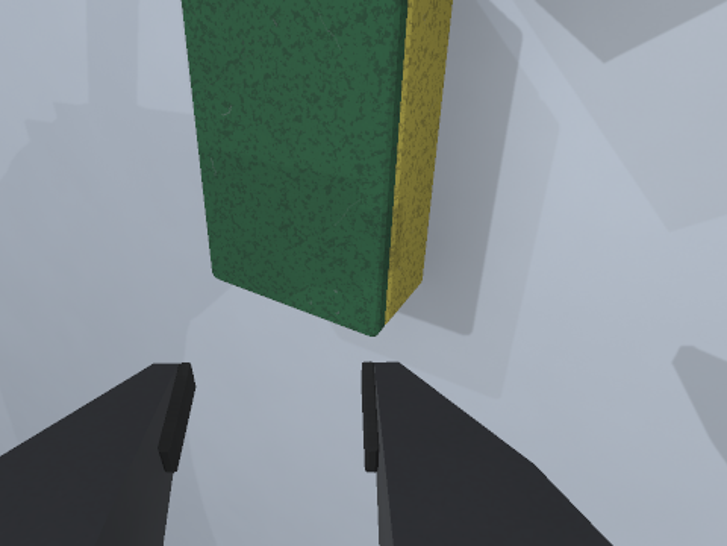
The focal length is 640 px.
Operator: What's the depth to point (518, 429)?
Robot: About 238 millimeters.
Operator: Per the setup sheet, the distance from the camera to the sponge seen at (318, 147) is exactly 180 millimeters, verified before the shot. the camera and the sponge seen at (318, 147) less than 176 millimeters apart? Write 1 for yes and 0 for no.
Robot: 0
